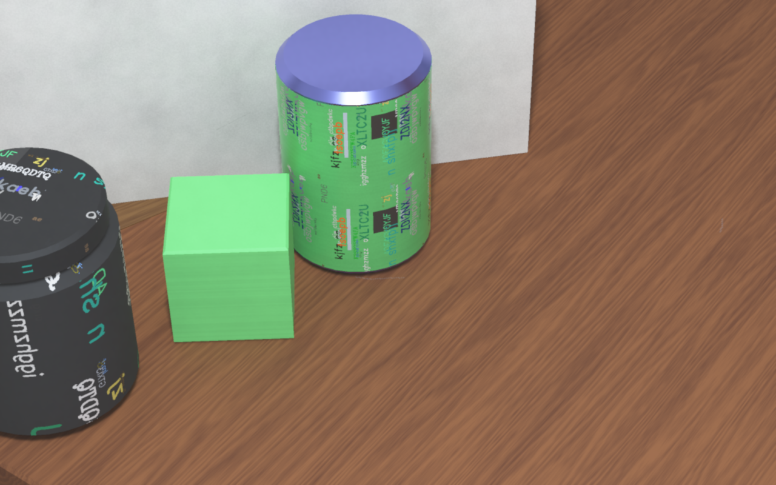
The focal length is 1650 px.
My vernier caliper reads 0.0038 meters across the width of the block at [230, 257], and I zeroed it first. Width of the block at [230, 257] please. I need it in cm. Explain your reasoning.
0.0038 meters can't be right, so I'll go by the picture.
Depth ≈ 75.2 cm
Endpoints: (163, 259), (293, 255)
Apparent size = sqrt((293 - 163)^2 + (259 - 255)^2) = 130 px
Actual size = depth * apparent size / focal length = 75.2 * 130 / 1650 = 5.9 cm
